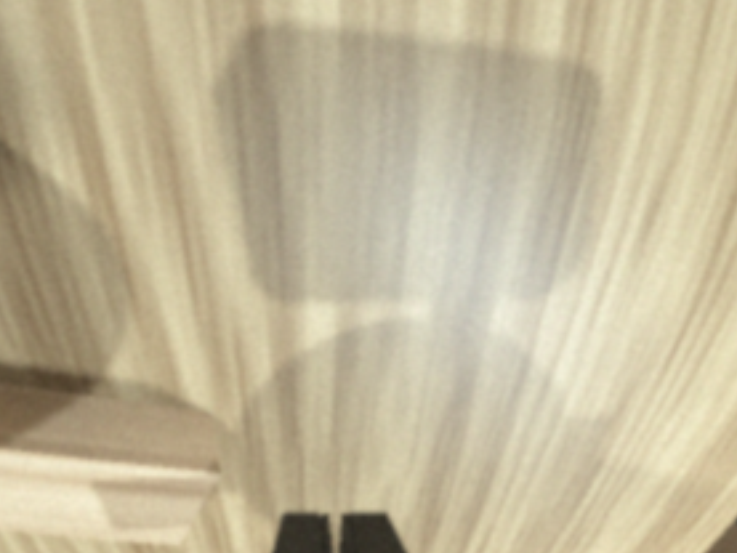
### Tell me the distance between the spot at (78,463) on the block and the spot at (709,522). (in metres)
0.341

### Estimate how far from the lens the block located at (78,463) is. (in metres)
0.129

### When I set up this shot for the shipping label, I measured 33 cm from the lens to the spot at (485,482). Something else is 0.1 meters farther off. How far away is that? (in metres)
0.43

